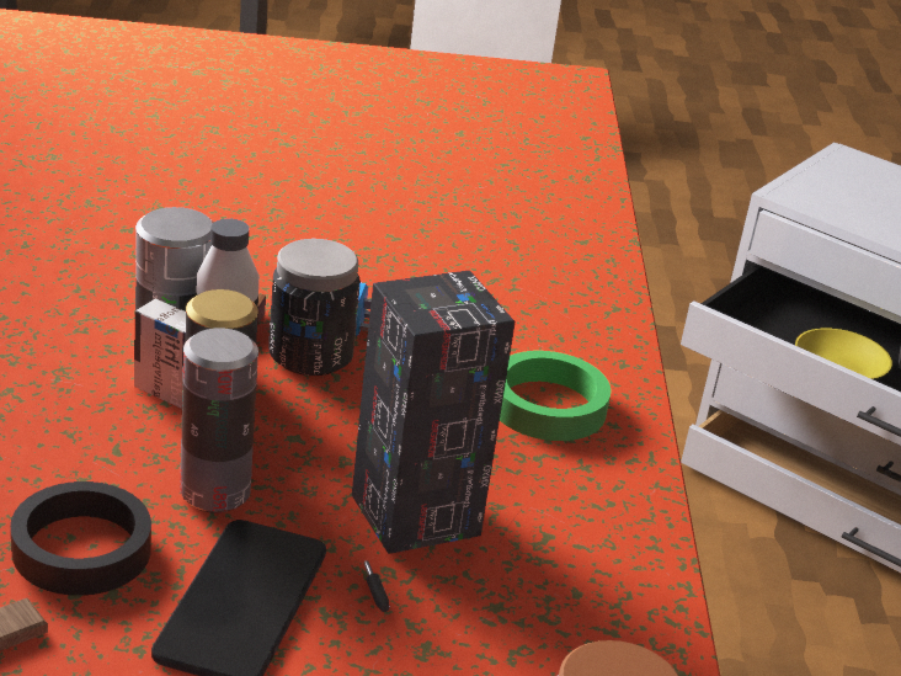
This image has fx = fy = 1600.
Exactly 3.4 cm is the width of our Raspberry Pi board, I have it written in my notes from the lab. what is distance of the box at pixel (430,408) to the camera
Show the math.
True size ≈ 10.3 cm
Endpoints: (360, 404), (499, 419)
Size in the image = sqrt((499 - 360)^2 + (419 - 404)^2) = 140 px
Distance from the camera = focal length * true size / size in the image = 1600 * 10.3 / 140 = 117.7 cm
